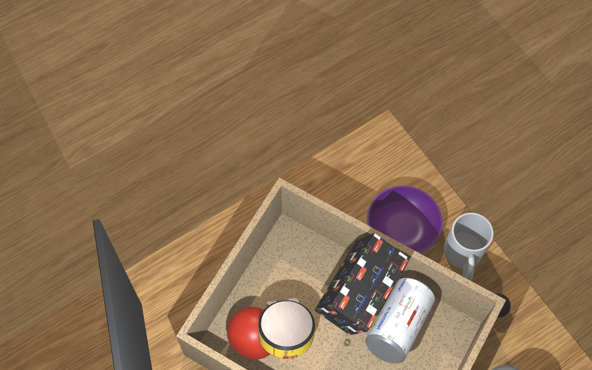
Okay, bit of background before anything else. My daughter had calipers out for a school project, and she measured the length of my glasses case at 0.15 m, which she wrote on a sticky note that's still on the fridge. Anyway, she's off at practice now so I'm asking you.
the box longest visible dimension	0.15 m
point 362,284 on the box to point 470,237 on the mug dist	0.29 m
